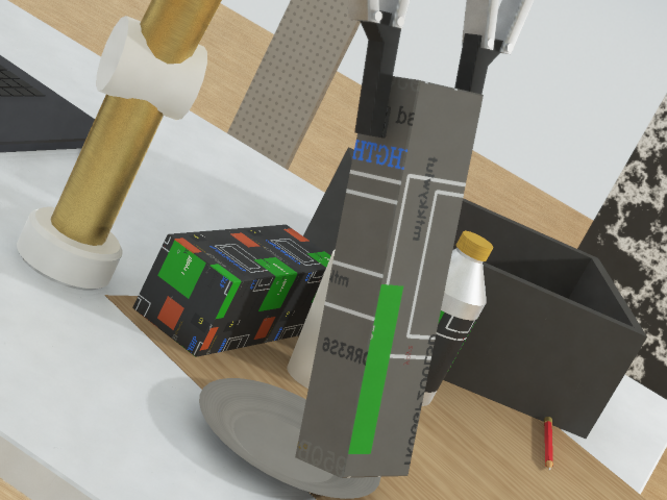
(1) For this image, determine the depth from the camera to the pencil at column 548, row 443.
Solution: 140.3 centimeters
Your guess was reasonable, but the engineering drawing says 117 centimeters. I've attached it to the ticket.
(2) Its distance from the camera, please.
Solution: 117 centimeters
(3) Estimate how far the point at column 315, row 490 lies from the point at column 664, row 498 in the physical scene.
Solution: 220.3 centimeters
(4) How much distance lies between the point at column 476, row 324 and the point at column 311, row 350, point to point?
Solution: 18.1 centimeters
